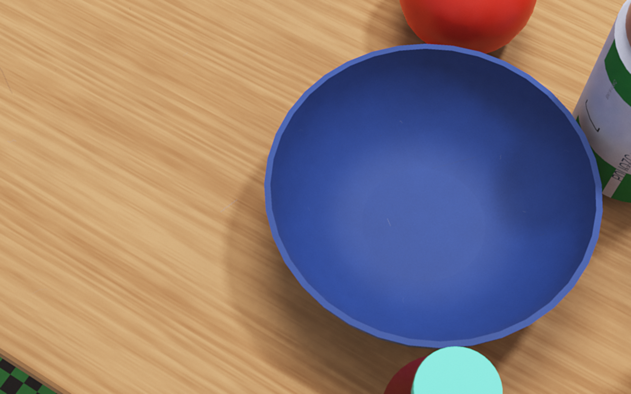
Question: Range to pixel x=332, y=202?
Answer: 19.6 inches.

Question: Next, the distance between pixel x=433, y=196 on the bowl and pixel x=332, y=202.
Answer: 2.1 inches.

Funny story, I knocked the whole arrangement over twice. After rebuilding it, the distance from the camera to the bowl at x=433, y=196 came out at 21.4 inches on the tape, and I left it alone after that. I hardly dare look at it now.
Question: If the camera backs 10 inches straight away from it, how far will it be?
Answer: 31.4 inches.

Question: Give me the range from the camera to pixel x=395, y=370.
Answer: 19.9 inches.

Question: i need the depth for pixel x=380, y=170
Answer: 21.7 inches.

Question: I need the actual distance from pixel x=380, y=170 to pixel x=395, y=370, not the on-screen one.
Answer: 4.6 inches.

